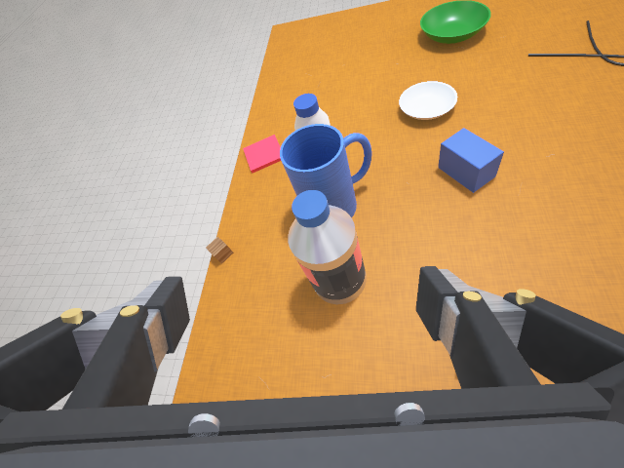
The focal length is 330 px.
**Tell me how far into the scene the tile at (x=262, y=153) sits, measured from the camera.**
Approx. 540mm

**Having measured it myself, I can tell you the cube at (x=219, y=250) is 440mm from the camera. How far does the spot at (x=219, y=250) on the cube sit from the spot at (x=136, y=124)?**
Approx. 1787mm

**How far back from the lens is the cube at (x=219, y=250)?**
440mm

